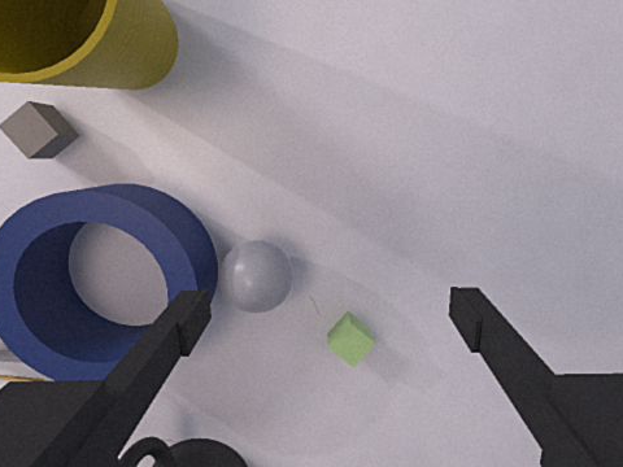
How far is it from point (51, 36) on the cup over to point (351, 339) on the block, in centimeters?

about 22.8 cm

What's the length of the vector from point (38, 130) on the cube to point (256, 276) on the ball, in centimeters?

about 13.9 cm

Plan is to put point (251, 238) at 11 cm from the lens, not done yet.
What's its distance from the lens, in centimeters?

about 26 cm

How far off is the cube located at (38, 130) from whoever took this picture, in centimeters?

about 22.7 cm

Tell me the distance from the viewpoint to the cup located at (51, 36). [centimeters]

about 21.3 cm

